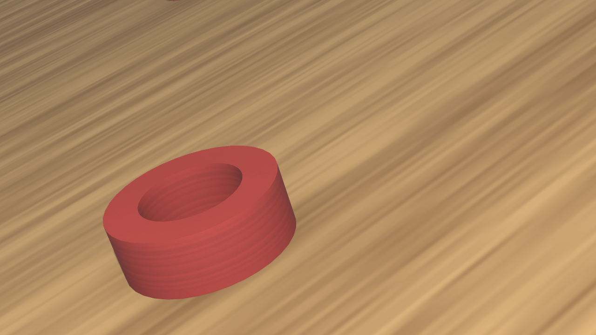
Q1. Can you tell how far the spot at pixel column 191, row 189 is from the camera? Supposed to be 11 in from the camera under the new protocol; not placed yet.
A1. 13.2 in

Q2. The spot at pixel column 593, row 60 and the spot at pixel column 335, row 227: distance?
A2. 4.4 in

